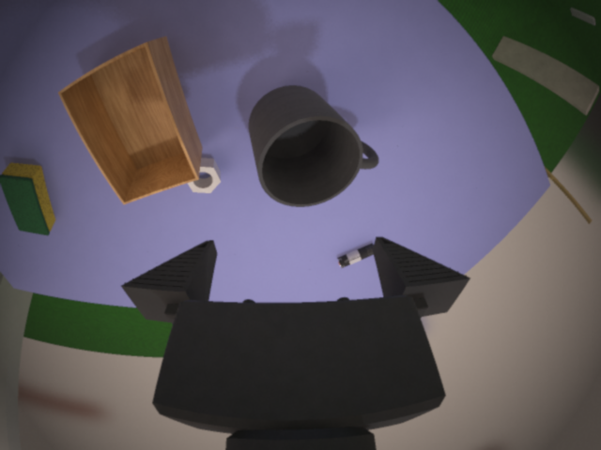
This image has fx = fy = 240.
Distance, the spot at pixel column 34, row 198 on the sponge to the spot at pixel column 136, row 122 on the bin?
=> 156 mm
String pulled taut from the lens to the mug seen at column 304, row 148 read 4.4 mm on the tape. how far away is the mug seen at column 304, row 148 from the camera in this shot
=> That 4.4 mm doesn't fit this picture. I'd estimate 247 mm.
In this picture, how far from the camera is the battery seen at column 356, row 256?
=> 422 mm
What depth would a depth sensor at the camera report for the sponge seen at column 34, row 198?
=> 148 mm
